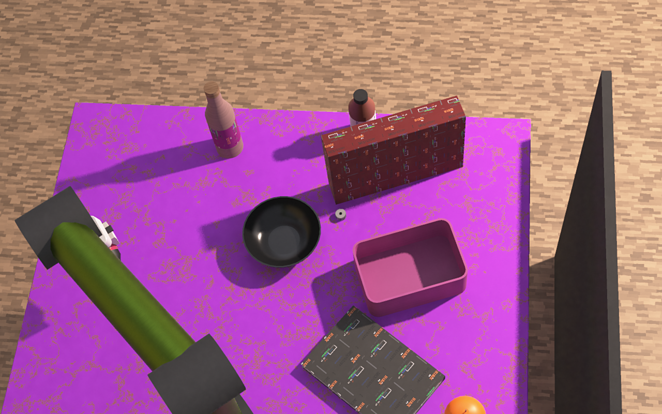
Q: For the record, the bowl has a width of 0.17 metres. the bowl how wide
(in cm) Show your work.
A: Physical size ≈ 17.0 cm (given)
No estimate is needed, so the answer is 17.0 cm.
